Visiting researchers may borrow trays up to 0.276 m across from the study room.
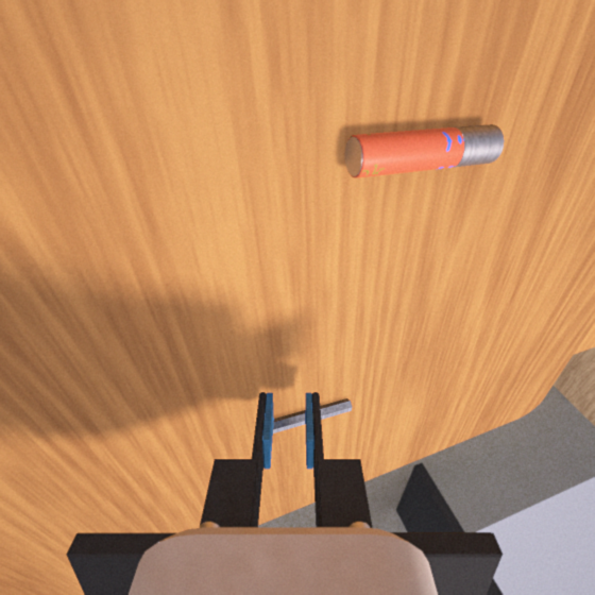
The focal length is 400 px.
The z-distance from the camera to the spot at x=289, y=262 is 0.123 m.
